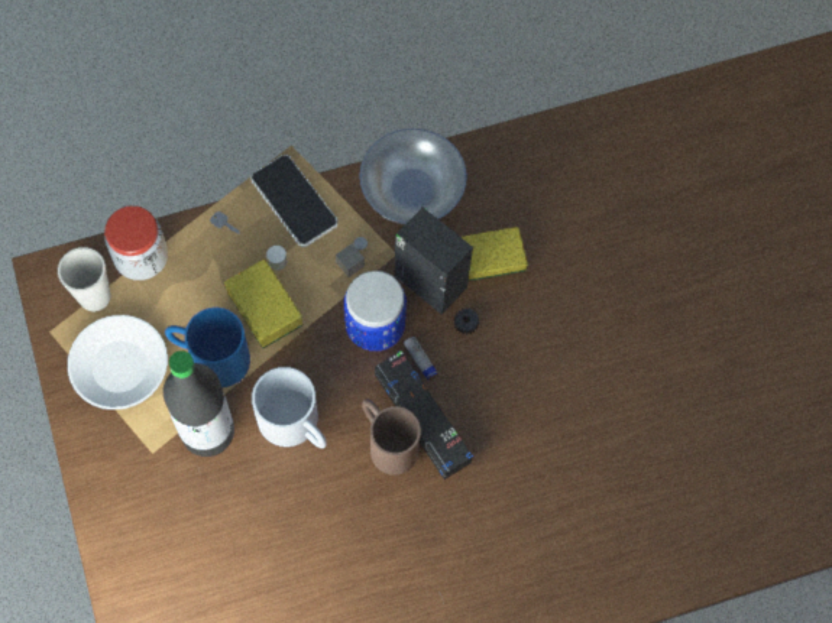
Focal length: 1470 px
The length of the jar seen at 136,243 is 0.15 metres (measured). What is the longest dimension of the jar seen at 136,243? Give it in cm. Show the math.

True size = 15.0 cm (your figure)
No estimate is needed, so the answer is 15.0 cm.
